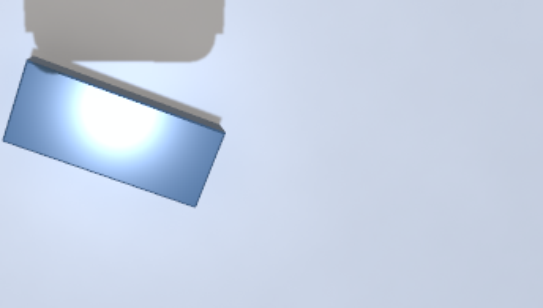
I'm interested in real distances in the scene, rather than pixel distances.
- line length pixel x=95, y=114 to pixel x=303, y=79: 122 mm
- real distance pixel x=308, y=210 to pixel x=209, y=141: 87 mm
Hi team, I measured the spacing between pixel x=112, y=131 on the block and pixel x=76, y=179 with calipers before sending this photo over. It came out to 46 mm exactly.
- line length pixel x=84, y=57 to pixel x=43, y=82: 34 mm
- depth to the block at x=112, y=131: 325 mm
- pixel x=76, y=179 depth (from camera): 352 mm
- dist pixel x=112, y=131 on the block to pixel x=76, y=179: 46 mm
